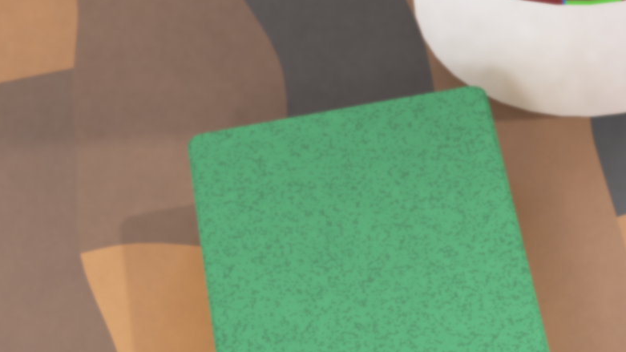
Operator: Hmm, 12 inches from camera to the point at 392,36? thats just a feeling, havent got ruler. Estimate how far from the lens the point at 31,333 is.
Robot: About 23.2 inches
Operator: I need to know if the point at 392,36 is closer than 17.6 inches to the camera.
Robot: No
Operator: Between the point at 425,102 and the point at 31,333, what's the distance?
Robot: About 4.2 inches
